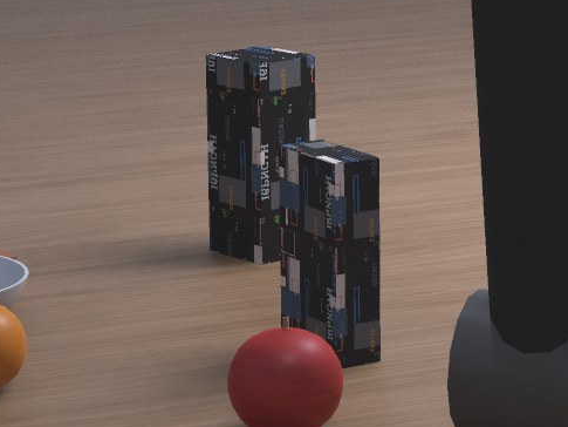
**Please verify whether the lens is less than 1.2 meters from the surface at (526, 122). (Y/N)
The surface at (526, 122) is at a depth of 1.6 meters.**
N.

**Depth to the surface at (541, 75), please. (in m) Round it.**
1.6

